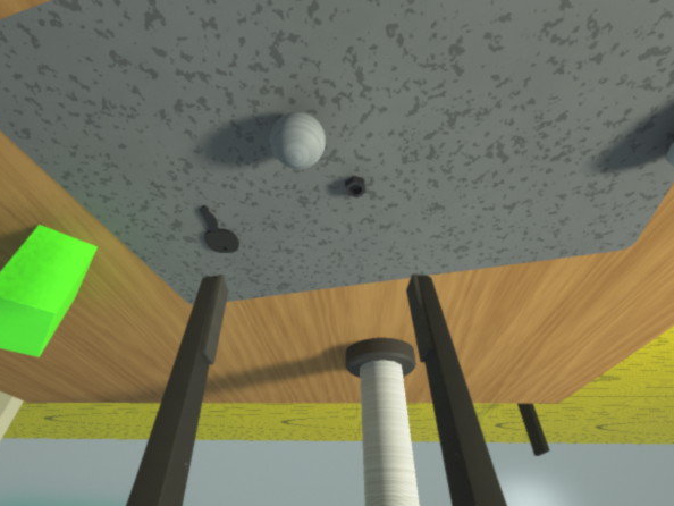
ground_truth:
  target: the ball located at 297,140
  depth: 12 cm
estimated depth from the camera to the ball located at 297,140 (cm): 12
